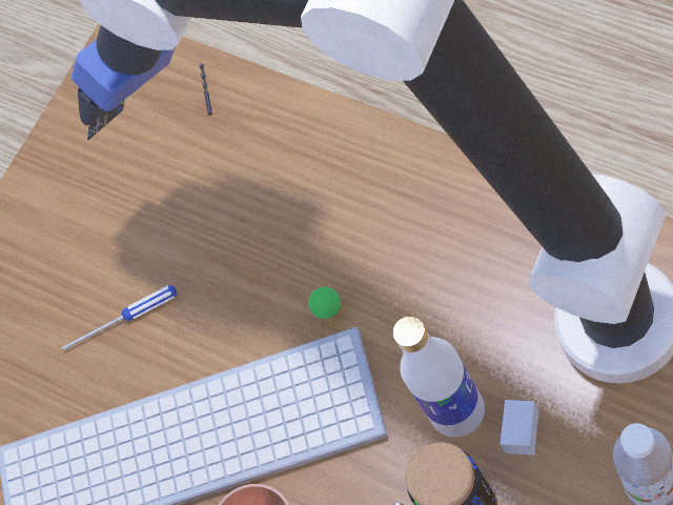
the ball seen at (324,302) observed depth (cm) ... 184
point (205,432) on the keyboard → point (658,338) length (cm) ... 50
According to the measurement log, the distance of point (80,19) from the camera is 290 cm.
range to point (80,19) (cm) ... 290
